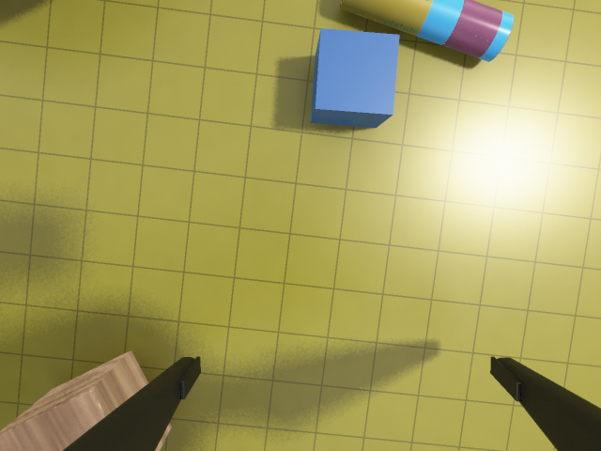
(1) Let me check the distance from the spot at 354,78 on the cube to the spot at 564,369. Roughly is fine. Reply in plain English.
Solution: Roughly 16cm.
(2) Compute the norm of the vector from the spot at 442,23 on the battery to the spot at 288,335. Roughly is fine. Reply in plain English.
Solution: Approximately 14cm.
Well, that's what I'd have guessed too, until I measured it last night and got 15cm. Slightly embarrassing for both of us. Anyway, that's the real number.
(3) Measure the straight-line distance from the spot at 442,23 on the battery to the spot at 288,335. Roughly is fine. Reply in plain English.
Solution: 15cm
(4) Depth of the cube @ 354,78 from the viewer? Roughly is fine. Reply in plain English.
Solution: 16cm.
